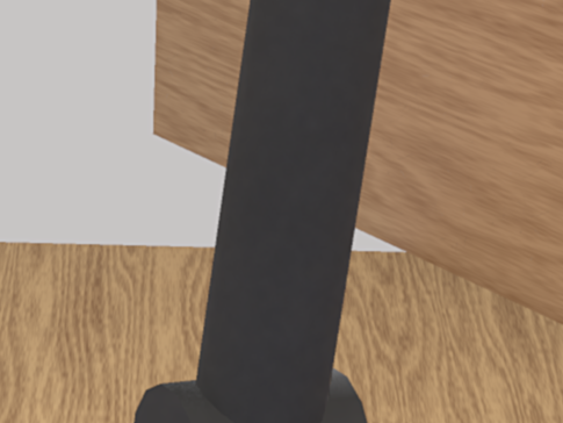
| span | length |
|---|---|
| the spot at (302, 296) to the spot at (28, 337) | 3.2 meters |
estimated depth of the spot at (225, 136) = 4.86 meters
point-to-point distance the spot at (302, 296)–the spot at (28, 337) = 3.2 meters
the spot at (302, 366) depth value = 0.99 meters
